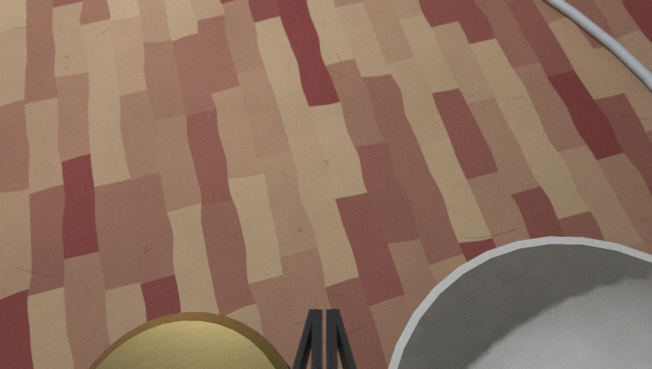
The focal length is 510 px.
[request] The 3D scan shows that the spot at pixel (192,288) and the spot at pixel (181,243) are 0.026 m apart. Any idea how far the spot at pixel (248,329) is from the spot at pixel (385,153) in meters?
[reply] Straight line: 0.13 m.
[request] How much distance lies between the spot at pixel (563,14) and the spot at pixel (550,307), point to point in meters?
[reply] It comes to 0.202 m.
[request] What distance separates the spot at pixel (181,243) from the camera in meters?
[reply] Depth: 0.272 m.
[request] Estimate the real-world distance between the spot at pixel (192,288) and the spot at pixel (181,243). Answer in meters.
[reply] Straight line: 0.026 m.
